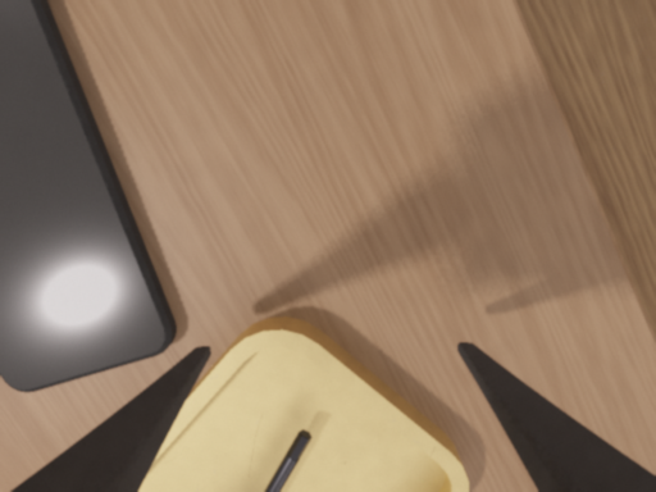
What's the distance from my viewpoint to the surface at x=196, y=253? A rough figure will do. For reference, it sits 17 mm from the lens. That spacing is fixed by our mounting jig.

It looks closer to 17 centimeters, so I'd double-check that 17 mm.

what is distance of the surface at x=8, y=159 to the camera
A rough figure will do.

16 centimeters.

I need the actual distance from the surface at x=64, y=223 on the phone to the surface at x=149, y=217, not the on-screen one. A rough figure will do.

3 centimeters.

